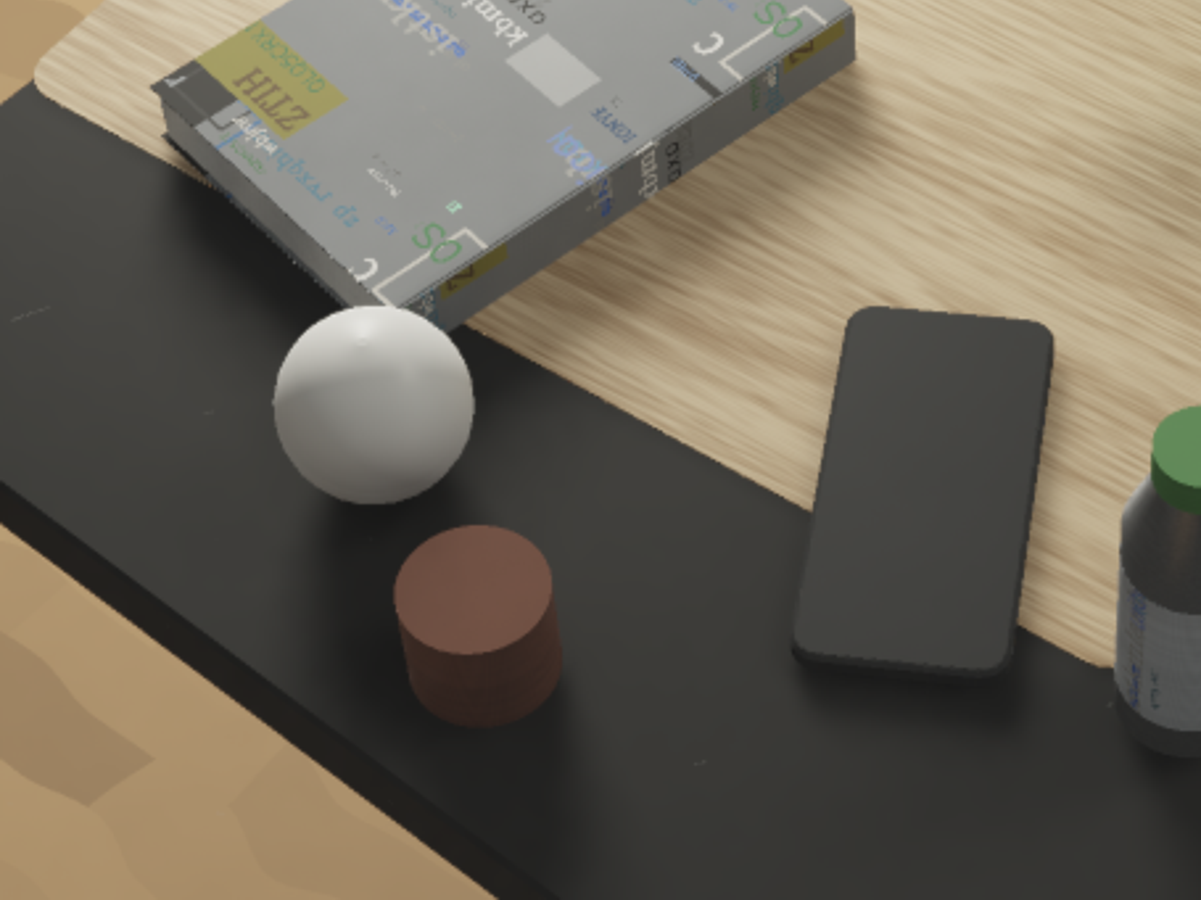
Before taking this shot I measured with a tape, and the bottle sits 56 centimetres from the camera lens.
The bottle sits 56 centimetres from the camera.
